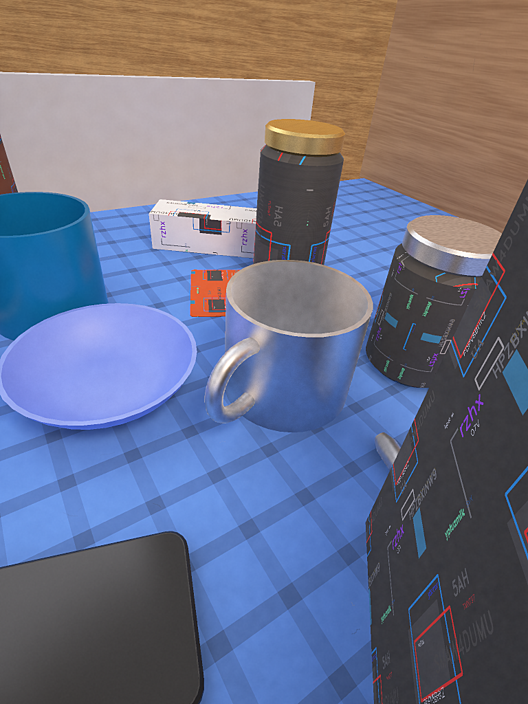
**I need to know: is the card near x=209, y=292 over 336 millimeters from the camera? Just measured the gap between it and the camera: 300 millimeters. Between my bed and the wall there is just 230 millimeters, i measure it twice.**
No

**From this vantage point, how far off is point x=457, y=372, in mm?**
99

